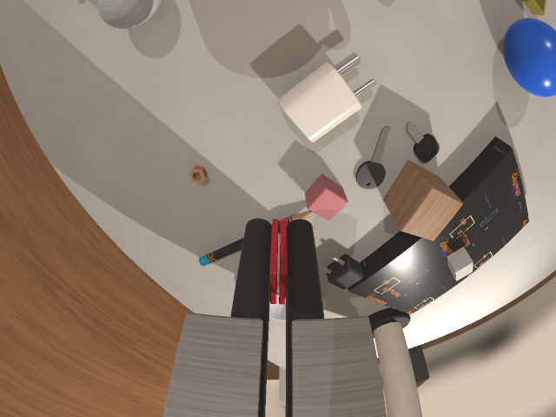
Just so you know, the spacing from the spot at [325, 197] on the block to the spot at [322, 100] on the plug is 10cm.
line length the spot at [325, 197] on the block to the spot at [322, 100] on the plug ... 10cm
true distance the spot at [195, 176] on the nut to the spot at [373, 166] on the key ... 20cm
